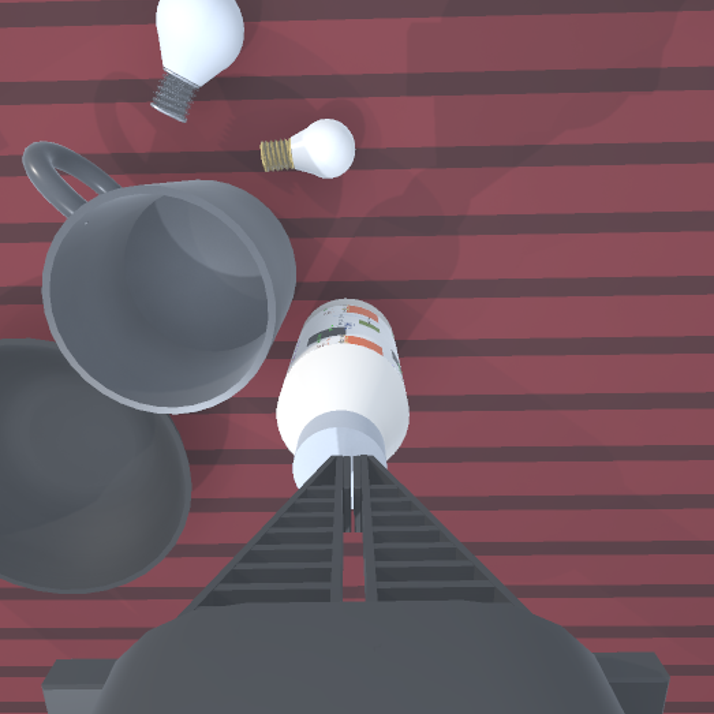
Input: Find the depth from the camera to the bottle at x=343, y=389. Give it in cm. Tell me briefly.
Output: The camera depth at the bottle at x=343, y=389 is 19.9 cm.
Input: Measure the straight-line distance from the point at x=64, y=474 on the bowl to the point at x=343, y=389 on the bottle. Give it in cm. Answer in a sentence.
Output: The straight-line distance between the point at x=64, y=474 on the bowl and the point at x=343, y=389 on the bottle is 21.7 cm.
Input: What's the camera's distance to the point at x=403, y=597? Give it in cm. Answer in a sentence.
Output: The camera is separated from the point at x=403, y=597 by 11.5 cm.
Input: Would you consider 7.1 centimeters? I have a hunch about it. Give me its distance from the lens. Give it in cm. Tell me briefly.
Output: The camera depth at the point at x=403, y=597 is 11.5 cm.
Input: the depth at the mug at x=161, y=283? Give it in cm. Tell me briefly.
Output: The camera depth at the mug at x=161, y=283 is 29.3 cm.
